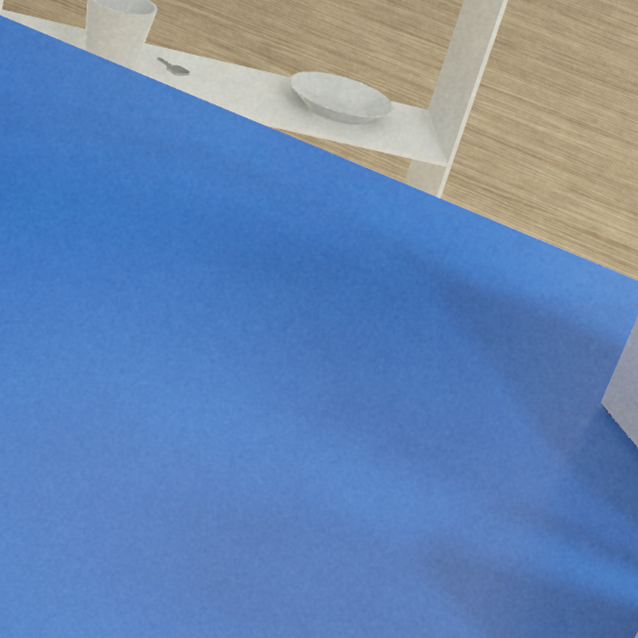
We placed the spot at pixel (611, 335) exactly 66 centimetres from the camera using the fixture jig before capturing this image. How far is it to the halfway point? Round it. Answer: It works out to 33 centimetres.
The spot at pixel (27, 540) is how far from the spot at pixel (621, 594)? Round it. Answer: 19 centimetres
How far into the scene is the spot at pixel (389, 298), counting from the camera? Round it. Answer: The depth is 63 centimetres.
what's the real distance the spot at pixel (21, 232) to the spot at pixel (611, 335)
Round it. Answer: Straight line: 25 centimetres.
